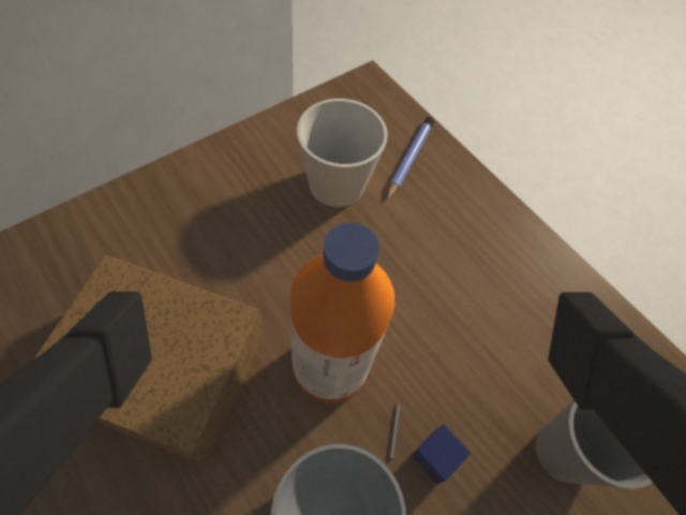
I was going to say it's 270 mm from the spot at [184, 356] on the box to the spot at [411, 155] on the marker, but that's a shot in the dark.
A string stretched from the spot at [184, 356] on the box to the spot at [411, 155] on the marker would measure 333 mm.
